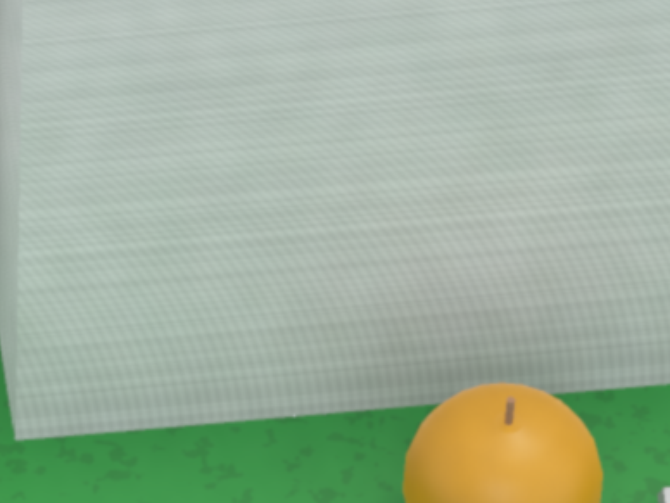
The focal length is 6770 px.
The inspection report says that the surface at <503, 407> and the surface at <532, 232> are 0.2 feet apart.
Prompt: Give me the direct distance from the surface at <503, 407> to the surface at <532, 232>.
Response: 0.2 feet

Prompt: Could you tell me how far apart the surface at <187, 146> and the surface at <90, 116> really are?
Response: 0.1 feet

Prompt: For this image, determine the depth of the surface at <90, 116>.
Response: 7 feet

